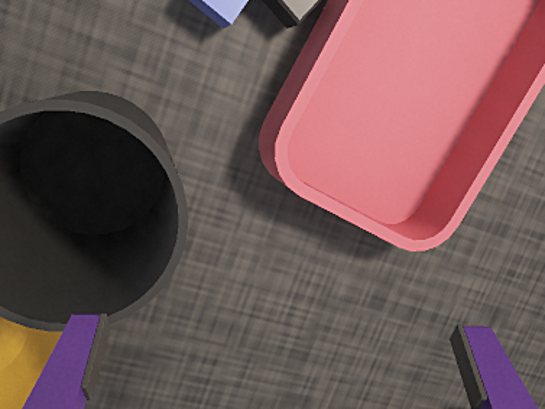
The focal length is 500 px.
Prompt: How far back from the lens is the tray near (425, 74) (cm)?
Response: 27.2cm from the camera.

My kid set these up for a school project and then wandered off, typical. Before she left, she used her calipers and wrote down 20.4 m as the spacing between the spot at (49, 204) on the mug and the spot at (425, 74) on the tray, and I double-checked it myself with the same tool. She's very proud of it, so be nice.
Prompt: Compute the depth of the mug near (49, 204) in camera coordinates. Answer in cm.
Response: 23.9cm from the camera.

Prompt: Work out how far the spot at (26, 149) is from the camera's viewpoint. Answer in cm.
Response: It's about 23cm away.

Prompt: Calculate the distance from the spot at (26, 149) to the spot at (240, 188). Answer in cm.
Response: About 10.5cm apart.

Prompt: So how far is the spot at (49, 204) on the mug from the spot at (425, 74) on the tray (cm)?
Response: I think there's been a mix-up: it looks like 20.4cm, not 20.4 m.

